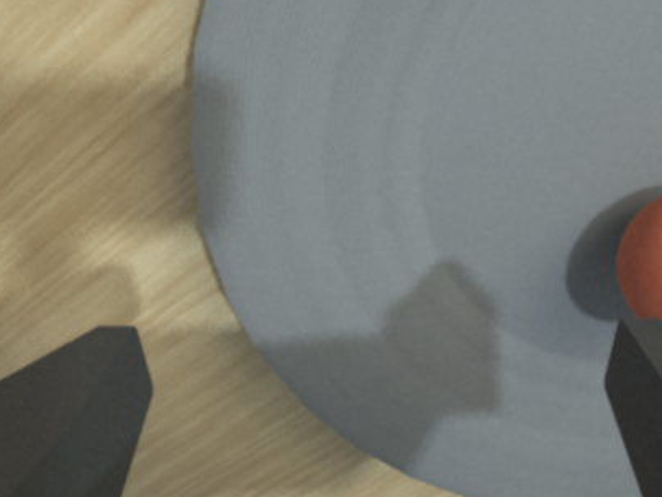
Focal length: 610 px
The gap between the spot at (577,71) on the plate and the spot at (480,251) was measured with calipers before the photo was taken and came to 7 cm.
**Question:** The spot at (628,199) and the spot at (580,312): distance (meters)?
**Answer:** 0.05

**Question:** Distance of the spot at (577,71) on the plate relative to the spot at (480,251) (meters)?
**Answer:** 0.07

